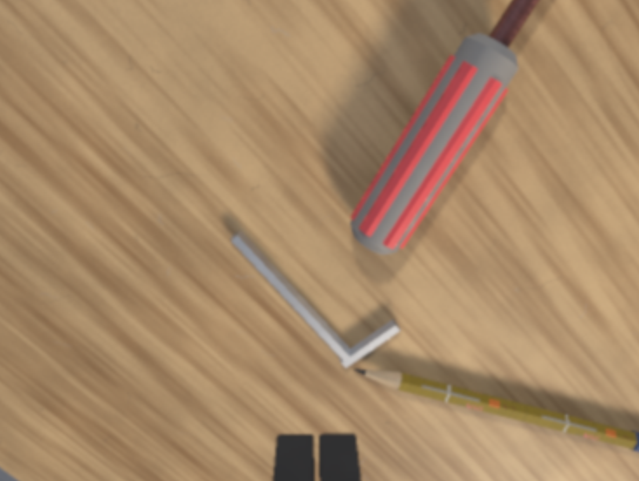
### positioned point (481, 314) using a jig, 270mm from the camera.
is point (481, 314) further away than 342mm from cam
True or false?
False.

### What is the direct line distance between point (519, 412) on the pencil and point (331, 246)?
I get 127mm.

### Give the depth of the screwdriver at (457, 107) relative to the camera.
The camera is 211mm from the screwdriver at (457, 107).

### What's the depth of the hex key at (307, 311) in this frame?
The depth is 261mm.

